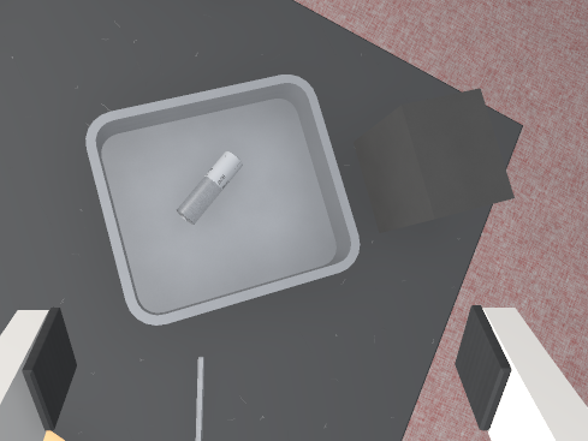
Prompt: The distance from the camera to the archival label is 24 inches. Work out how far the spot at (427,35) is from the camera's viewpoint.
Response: 53.6 inches

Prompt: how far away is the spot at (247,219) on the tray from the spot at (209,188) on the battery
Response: 1.3 inches

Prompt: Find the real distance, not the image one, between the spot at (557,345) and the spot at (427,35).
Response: 32 inches

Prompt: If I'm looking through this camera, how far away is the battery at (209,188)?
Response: 13 inches

